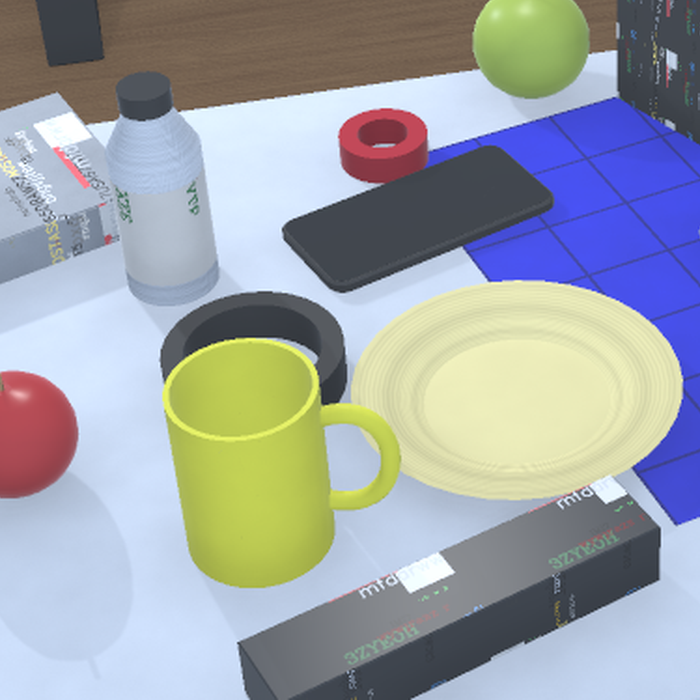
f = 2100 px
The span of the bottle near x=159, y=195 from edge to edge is 5.3 cm.
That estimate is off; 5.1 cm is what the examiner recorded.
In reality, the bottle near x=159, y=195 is 5.1 cm wide.
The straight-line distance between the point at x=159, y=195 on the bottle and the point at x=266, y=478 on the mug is 22.8 cm.
